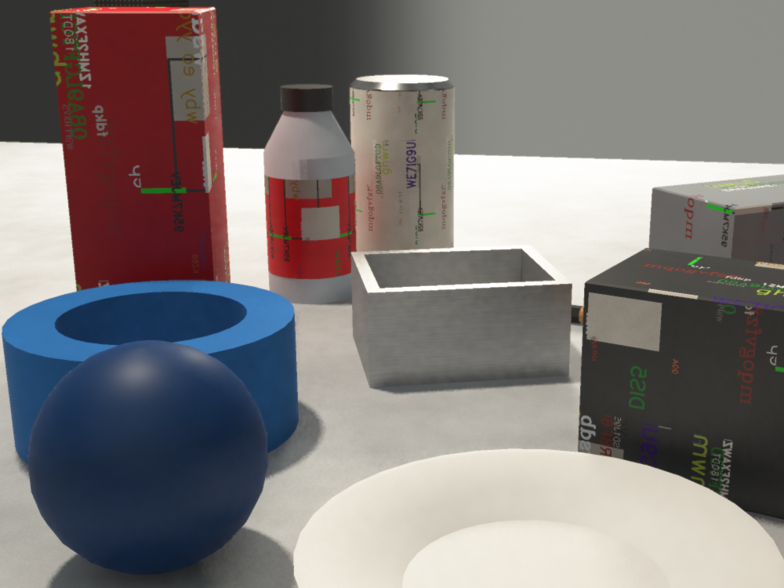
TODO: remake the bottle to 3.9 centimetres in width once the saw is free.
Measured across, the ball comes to 6.9 centimetres.
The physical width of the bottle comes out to 5.1 centimetres.
